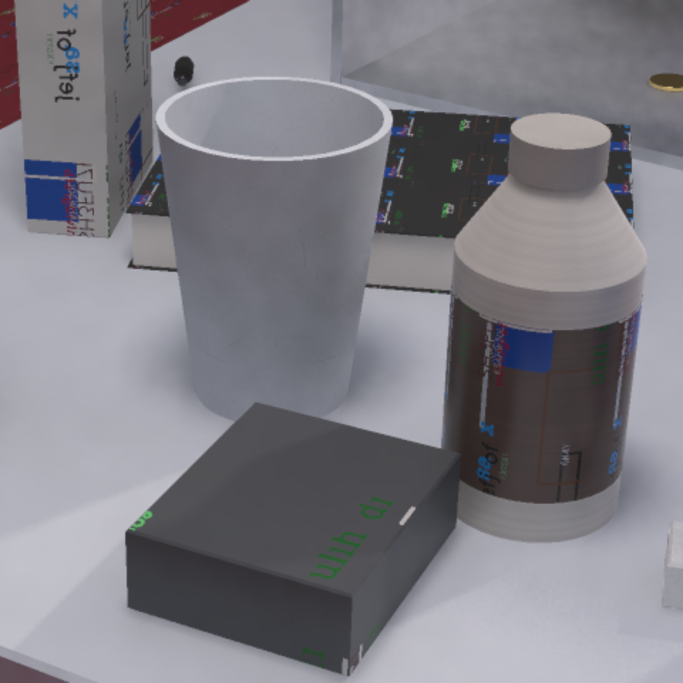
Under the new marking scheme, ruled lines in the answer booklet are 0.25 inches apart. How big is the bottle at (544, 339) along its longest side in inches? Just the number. 5.4
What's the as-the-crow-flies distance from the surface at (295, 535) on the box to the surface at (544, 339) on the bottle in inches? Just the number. 3.8
